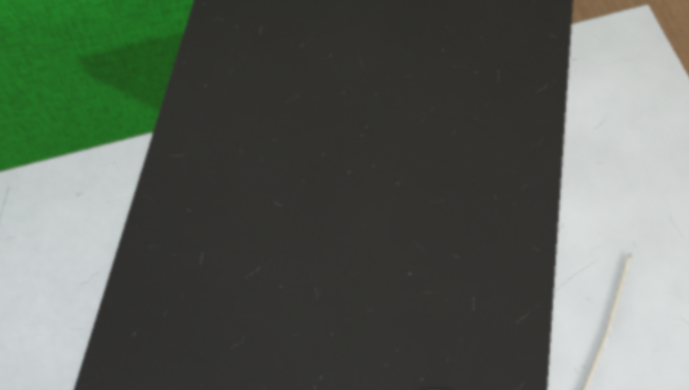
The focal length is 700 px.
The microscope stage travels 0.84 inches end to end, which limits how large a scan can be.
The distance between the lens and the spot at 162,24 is 31 inches.
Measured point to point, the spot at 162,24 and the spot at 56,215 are 16 inches apart.
